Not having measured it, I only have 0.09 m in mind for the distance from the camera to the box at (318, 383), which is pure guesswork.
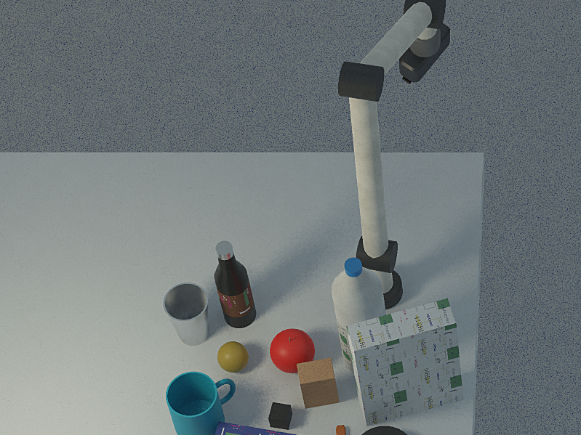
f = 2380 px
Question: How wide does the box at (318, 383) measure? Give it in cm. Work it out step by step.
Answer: Depth ≈ 418.8 cm
Edge pixels: (300, 386), (334, 380)
Size in the image = √((334 - 300)² + (386 - 380)²) = 35 px
Actual size = depth · size in the image / focal length = 418.8 · 35 / 2380 = 6.2 cm
